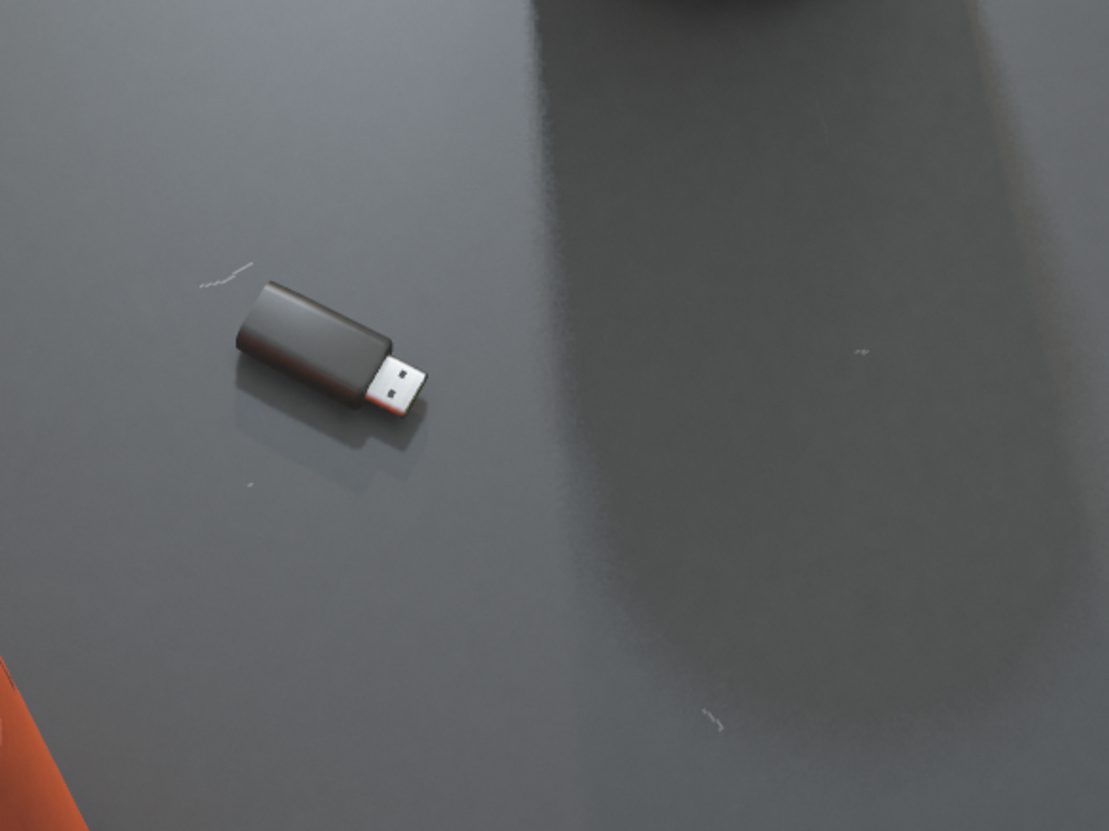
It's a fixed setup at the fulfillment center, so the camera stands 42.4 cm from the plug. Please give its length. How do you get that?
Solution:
Distance = 42.4 cm (from the question)
Edge pixels: (250, 313), (415, 395)
Apparent span = sqrt((415 - 250)^2 + (395 - 313)^2) = 184 px
Focal length ≈ 2560 px
True span = distance * apparent span / focal length = 42.4 * 184 / 2560 = 3.0 cm
